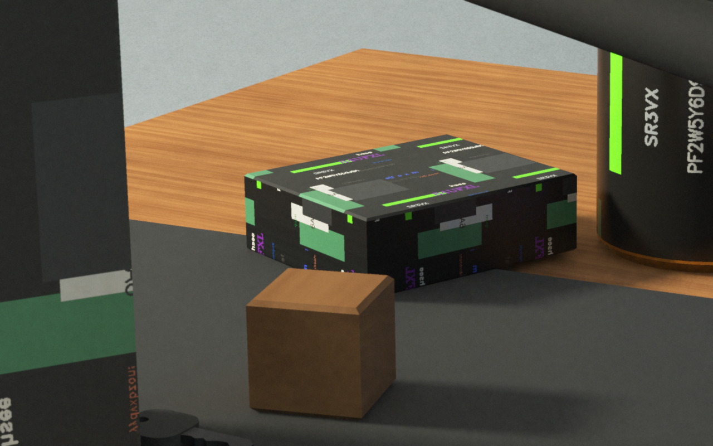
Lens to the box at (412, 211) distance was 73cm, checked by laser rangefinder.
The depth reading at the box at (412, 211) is 73cm.
